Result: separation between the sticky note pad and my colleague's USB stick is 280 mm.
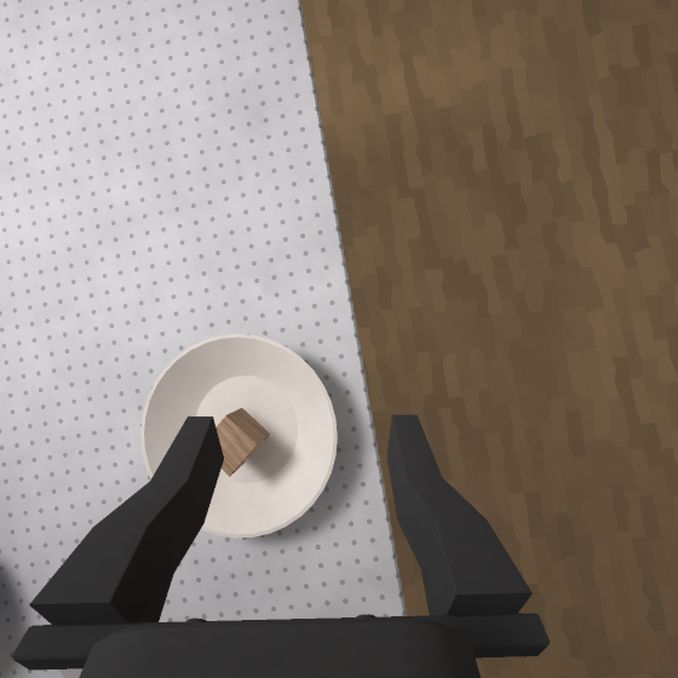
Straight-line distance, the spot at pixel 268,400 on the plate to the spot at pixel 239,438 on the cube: 45 mm.
